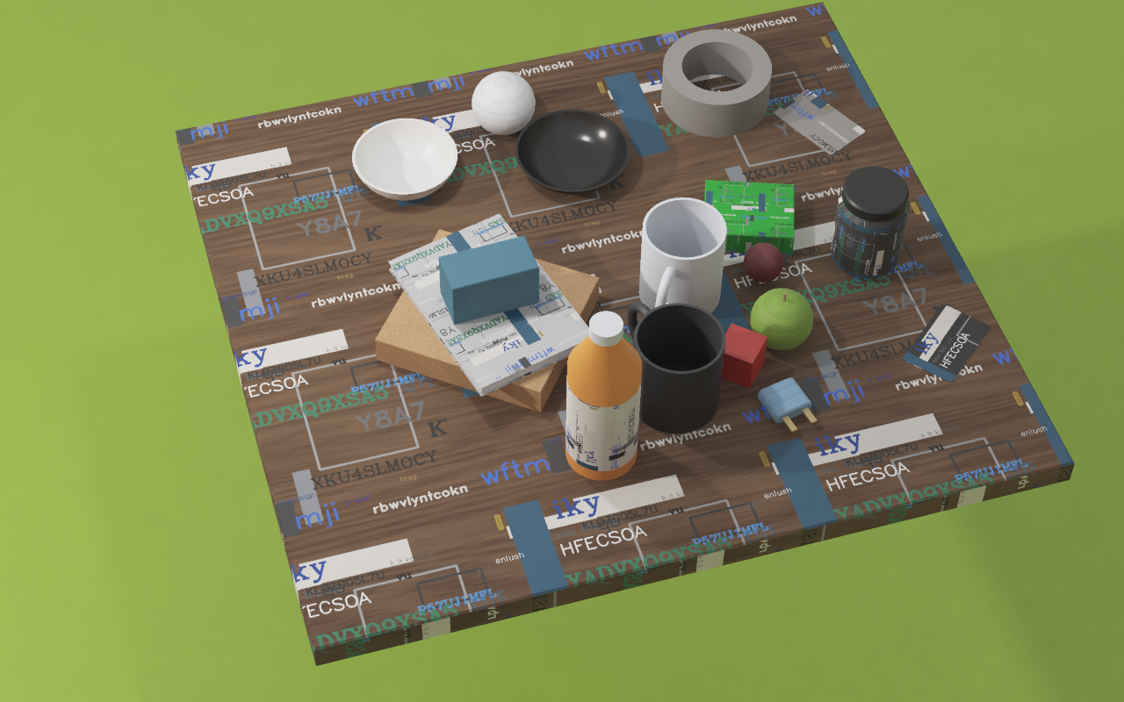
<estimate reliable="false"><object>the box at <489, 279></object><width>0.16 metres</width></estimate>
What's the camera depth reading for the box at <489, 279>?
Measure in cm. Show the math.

Physical size ≈ 6.5 cm
Endpoints: (481, 247), (497, 312)
Size in the image = √((497 − 481)² + (312 − 247)²) = 67 px
Focal length ≈ 2250 px
Depth = focal length × physical size ÷ size in the image = 2250 × 6.5 ÷ 67 = 218.3 cm
